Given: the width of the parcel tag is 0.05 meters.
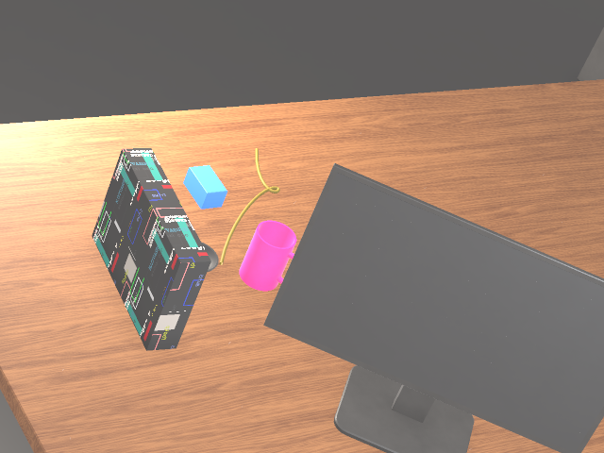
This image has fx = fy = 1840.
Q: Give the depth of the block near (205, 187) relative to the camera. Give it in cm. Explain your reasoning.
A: Physical size ≈ 5.5 cm
Edge pixels: (191, 195), (217, 178)
Apparent size = √((217 − 191)² + (195 − 178)²) = 31 px
Depth = focal length × physical size ÷ apparent size = 1840 × 5.5 ÷ 31 = 326.5 cm
